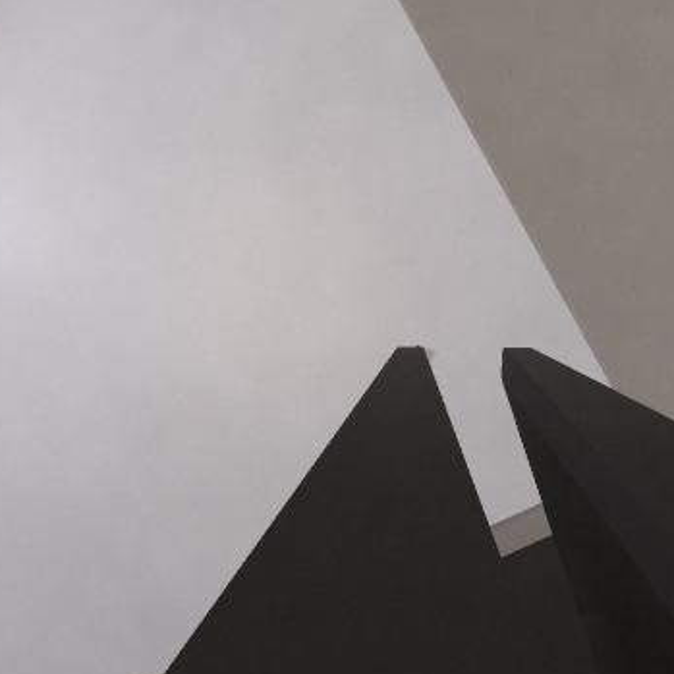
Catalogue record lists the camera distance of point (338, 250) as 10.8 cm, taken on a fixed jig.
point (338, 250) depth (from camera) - 10.8 cm.
